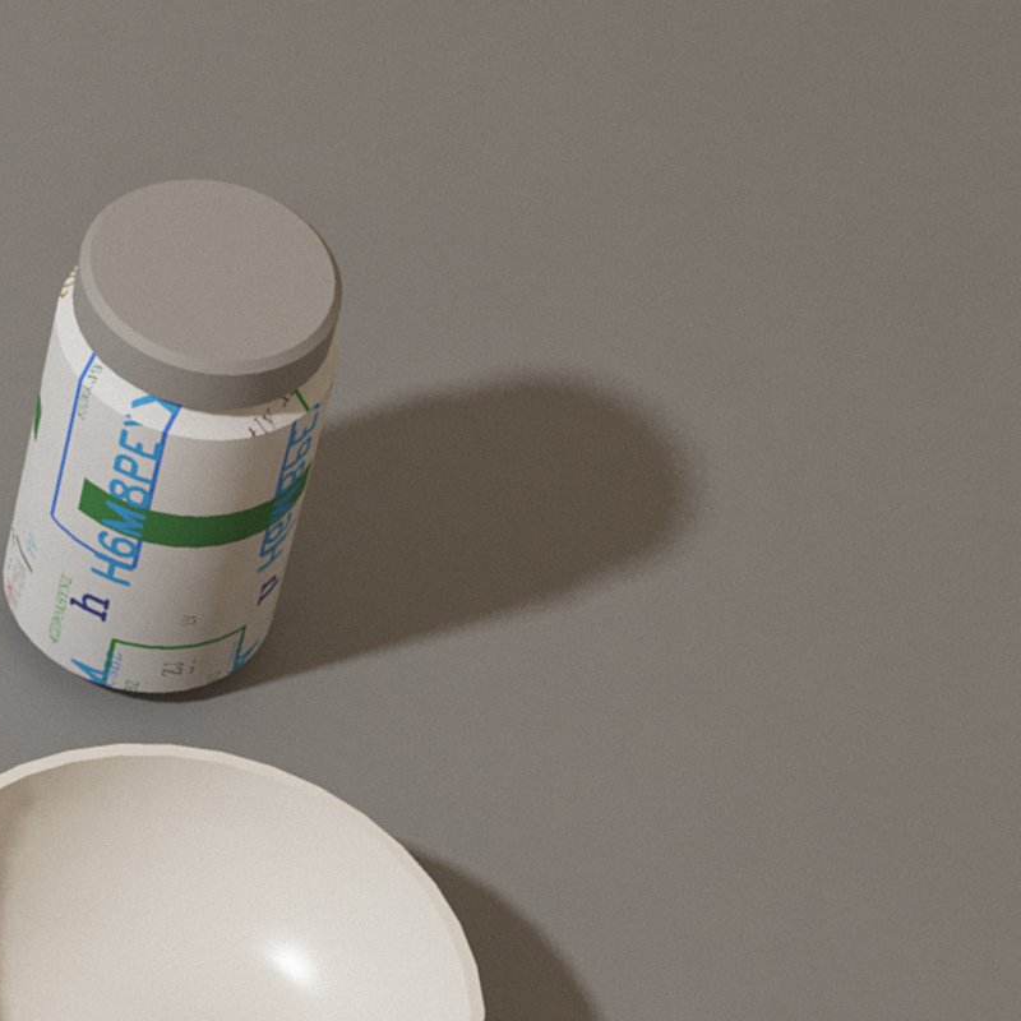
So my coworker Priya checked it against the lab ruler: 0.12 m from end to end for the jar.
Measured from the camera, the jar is 1.32 m away.
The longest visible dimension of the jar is 0.12 m.
